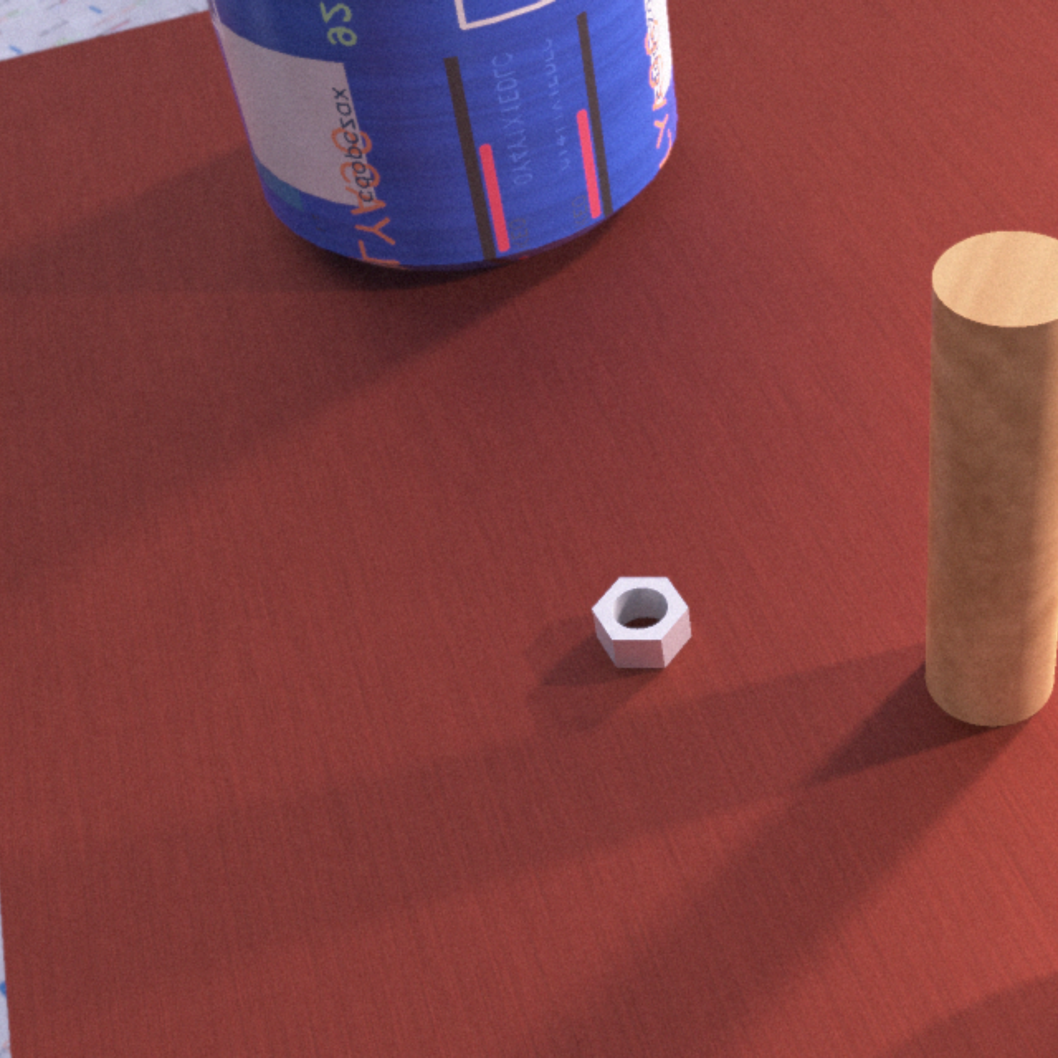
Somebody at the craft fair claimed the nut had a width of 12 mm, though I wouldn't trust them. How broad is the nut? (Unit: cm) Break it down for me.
Distance ≈ 27.0 cm
Endpoints: (595, 622), (688, 622)
Size in the image = 688 − 595 = 93 px
Focal length ≈ 1770 px
Actual size = distance × size in the image ÷ focal length = 27.0 × 93 ÷ 1770 = 1.4 cm
